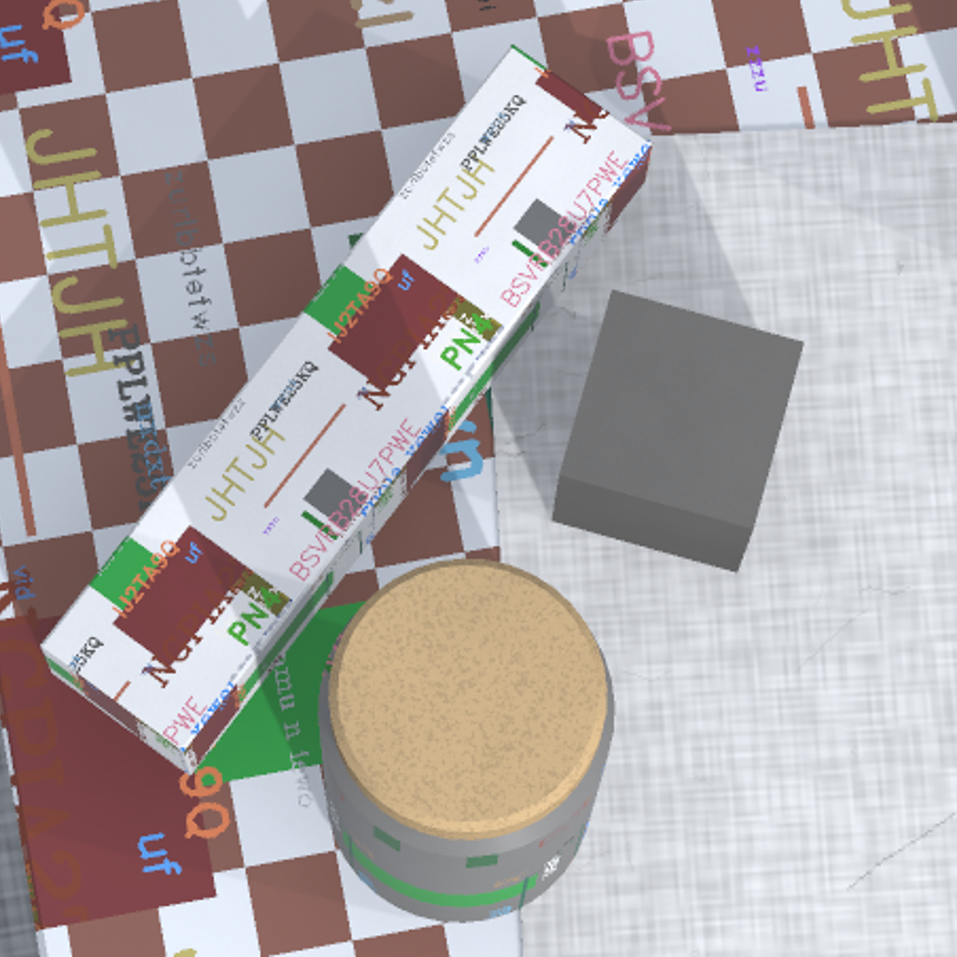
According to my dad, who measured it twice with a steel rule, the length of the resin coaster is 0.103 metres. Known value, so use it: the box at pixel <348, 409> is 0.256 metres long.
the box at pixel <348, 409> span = 0.256 metres
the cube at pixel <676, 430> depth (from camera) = 1.316 metres
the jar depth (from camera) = 1.178 metres
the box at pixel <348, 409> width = 0.064 metres
